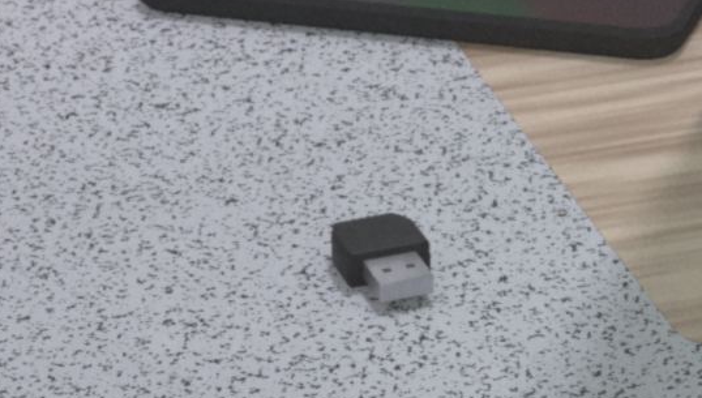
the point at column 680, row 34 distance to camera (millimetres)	858
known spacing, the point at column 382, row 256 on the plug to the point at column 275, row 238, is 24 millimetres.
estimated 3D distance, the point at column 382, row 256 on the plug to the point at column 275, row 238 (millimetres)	24
